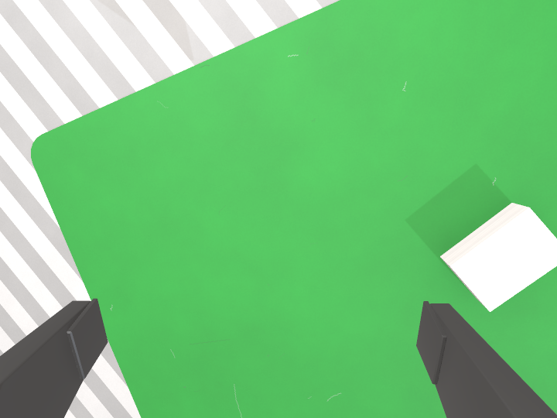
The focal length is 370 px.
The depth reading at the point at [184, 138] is 0.22 meters.
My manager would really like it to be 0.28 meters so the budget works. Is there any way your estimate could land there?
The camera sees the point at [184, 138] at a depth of 0.22 meters.
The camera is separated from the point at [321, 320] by 0.22 meters.
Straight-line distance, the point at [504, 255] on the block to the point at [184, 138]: 0.18 meters.
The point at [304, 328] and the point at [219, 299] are 0.05 meters apart.
